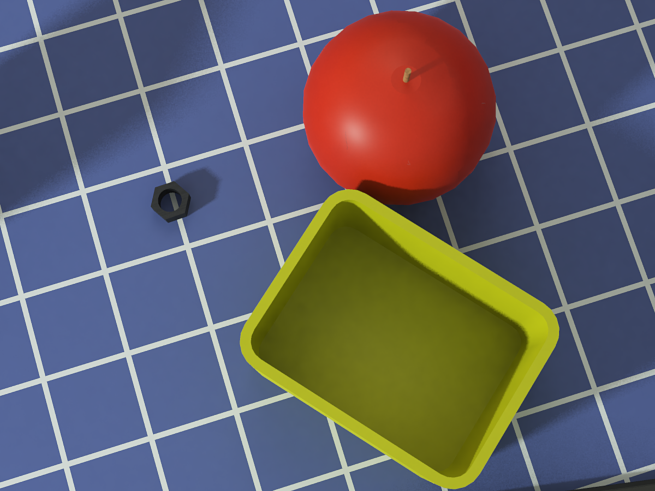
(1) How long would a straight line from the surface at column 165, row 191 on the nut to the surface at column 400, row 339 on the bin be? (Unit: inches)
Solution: 5
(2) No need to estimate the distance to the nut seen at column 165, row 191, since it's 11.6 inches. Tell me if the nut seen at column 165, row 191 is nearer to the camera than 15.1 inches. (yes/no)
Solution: yes
